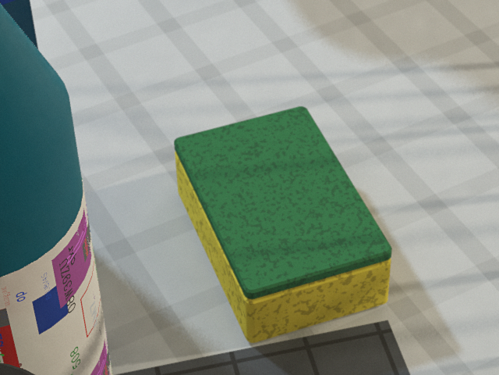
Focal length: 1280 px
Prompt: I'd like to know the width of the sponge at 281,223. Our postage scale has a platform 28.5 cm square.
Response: Around 7.5 cm, I'd say.

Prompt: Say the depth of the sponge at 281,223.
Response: Maybe 57 cm.

